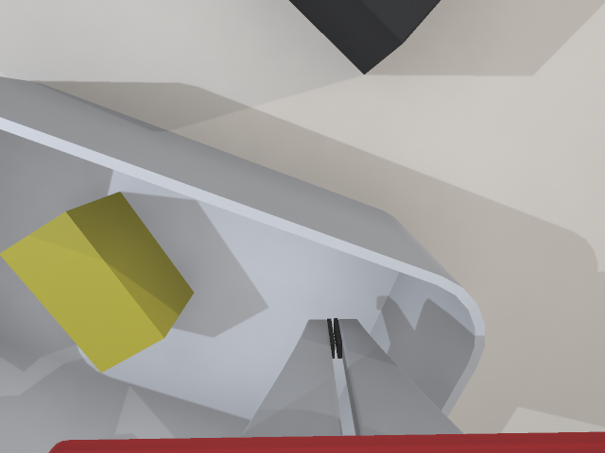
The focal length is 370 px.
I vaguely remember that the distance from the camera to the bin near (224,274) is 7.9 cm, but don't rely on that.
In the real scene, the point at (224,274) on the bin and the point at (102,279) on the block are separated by 4.9 cm, point to point.
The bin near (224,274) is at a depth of 15.8 cm.
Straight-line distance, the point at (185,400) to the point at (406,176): 14.4 cm.
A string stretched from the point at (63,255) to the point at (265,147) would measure 7.9 cm.
